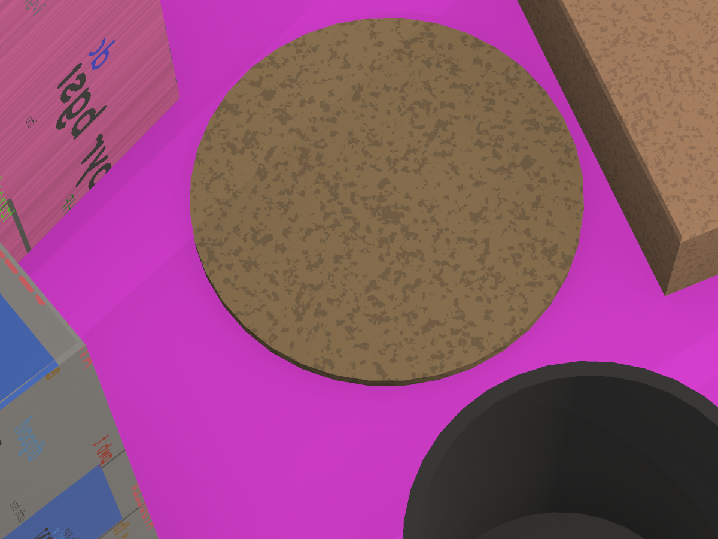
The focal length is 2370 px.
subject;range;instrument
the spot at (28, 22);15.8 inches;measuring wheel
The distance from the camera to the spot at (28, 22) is 15.8 inches.
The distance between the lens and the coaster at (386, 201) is 18.4 inches.
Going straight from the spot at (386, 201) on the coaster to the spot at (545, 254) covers 1.3 inches.
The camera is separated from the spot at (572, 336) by 18.1 inches.
